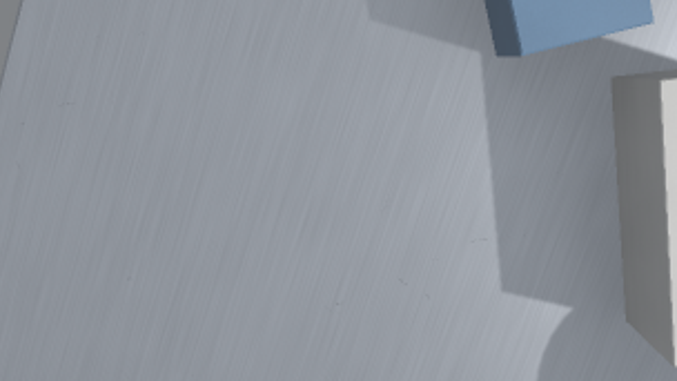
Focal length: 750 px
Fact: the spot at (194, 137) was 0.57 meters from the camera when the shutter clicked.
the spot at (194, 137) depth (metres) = 0.57
